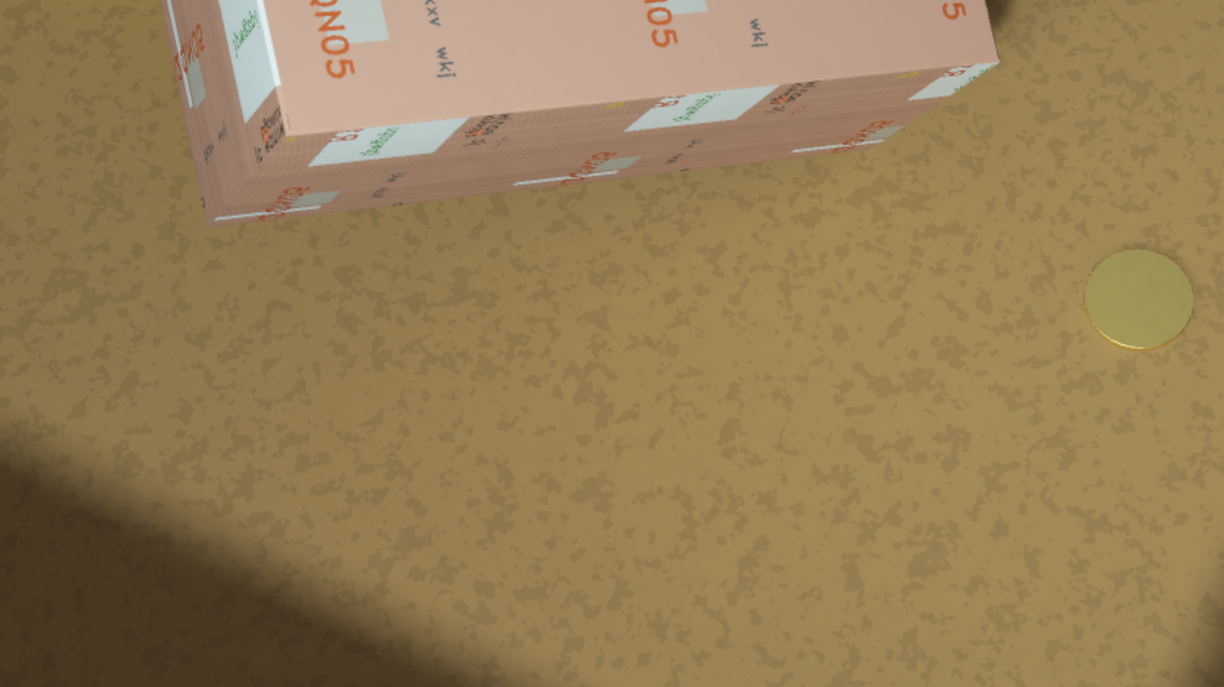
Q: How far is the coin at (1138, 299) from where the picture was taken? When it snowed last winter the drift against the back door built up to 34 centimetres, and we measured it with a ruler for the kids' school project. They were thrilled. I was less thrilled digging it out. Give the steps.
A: Physical size: about 2.5 cm
Endpoints: (1084, 300), (1193, 300)
Size in pixels = 1193 - 1084 = 109 px
Focal length: about 2830 px
Distance = focal length * physical size / size in pixels = 2830 * 2.5 / 109 = 64.9 cm
